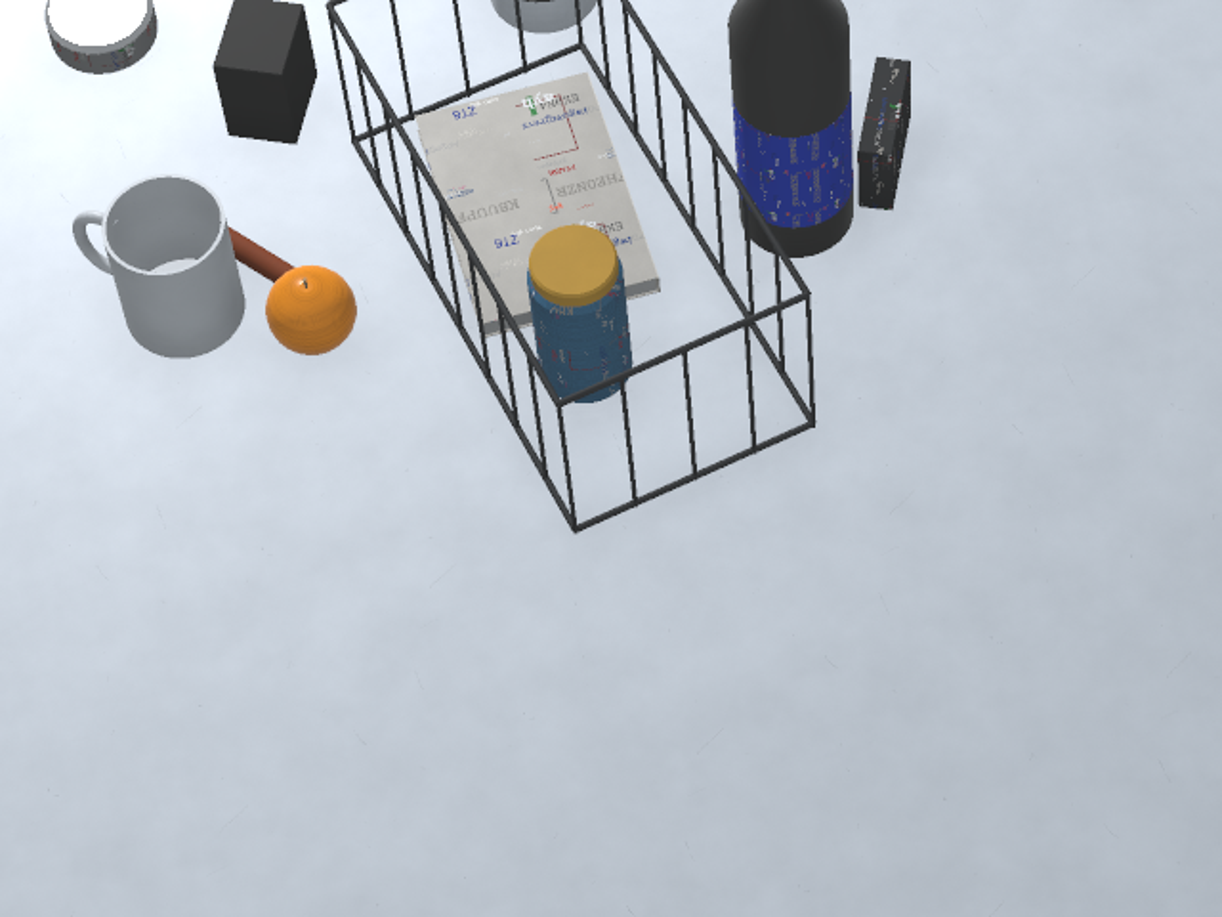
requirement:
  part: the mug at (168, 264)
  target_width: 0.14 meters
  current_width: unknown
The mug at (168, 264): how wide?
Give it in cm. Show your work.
Depth: about 320.0 cm
Edges: (119, 297), (228, 234)
Size in the image = sqrt((228 - 119)^2 + (297 - 234)^2) = 126 px
Focal length: about 4330 px
True size = depth * size in the image / focal length = 320.0 * 126 / 4330 = 9.3 cm
